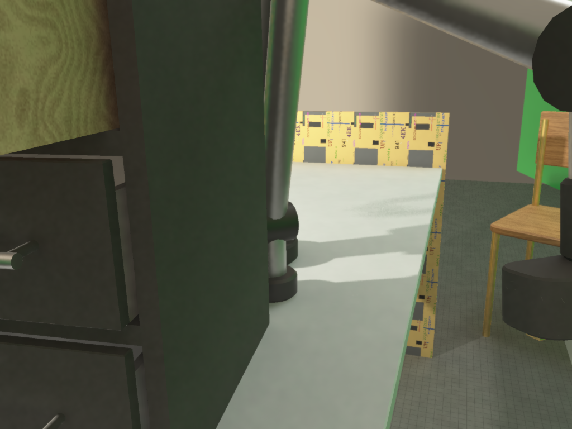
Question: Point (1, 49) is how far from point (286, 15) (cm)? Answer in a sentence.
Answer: The distance from point (286, 15) to point (1, 49) is 42.3 cm.

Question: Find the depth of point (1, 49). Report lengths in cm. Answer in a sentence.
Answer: The range from the camera to point (1, 49) is 25.1 cm.

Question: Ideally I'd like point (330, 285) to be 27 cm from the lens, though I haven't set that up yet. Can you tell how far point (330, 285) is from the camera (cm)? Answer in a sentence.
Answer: The z-distance from the camera to point (330, 285) is 83.2 cm.

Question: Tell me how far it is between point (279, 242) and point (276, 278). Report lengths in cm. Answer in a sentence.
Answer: The segment joining point (279, 242) and point (276, 278) has a length of 5.4 cm.

